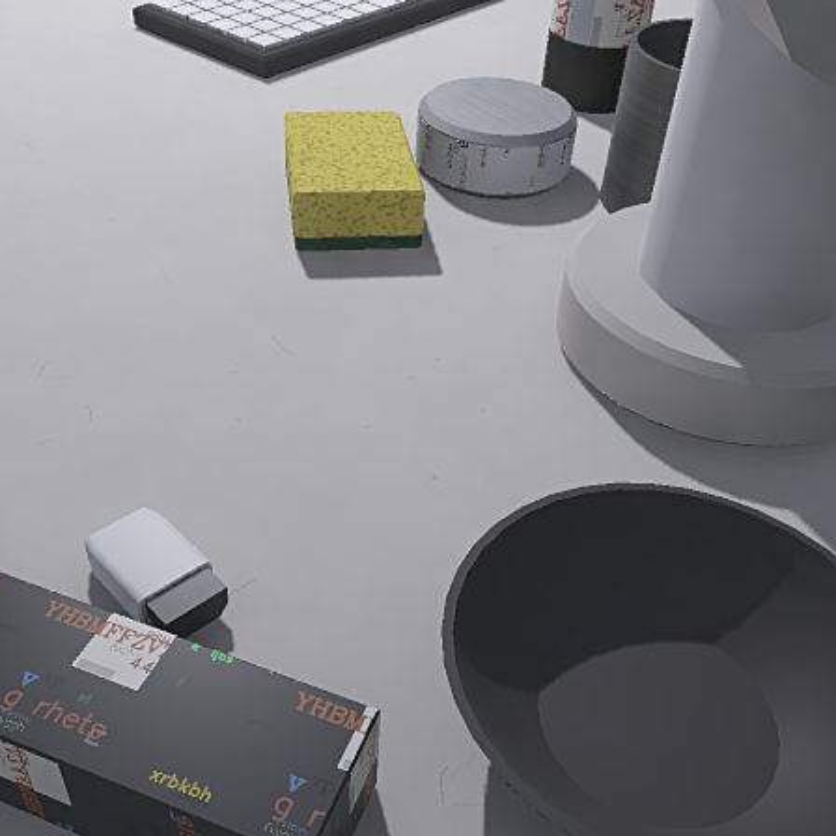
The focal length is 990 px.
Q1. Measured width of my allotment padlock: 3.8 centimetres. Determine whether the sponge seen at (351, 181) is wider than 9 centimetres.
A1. No

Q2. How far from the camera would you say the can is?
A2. 49.3 centimetres

